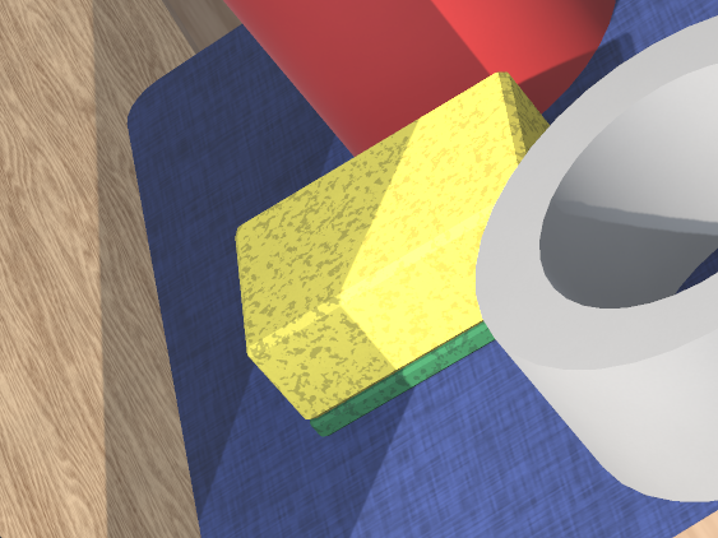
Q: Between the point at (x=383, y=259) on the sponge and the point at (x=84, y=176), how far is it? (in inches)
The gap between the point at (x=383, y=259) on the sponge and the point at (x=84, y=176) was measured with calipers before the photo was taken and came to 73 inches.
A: 73 inches
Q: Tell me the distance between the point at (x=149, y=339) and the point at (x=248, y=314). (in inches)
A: ~64 inches
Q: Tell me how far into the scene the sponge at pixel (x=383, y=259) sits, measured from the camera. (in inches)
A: ~36.8 inches
